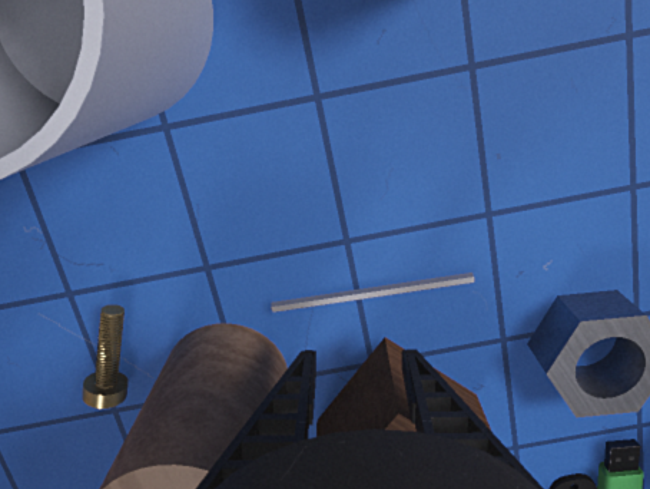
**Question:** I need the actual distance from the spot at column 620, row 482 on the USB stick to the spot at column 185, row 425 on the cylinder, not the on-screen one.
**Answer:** ~17.6 cm.

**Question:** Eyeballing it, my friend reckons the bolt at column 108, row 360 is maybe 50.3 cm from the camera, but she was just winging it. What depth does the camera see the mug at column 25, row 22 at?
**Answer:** ~16.7 cm.

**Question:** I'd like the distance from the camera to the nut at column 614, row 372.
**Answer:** ~20 cm.

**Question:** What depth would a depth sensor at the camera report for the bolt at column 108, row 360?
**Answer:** ~19.8 cm.

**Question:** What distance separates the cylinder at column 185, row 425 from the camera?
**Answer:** ~15.2 cm.

